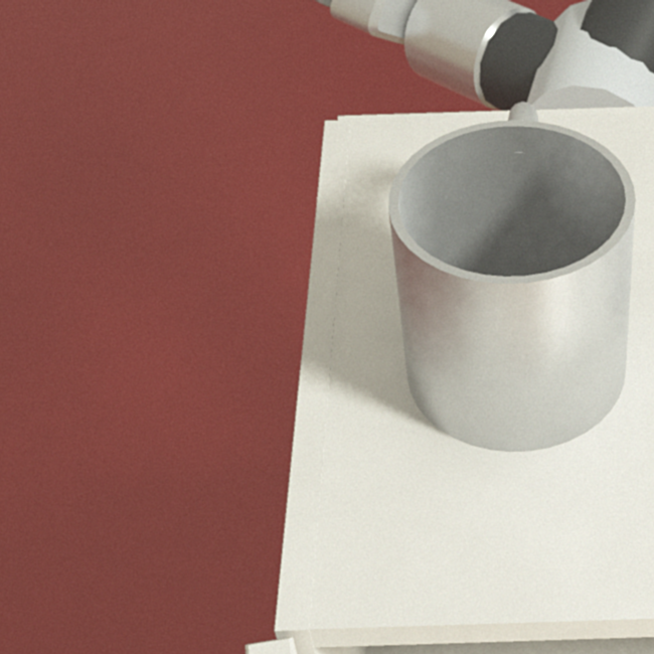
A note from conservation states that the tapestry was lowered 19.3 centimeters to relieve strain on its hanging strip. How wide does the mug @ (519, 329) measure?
approximately 7.3 centimeters

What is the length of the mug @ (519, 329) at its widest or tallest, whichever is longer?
approximately 10.6 centimeters

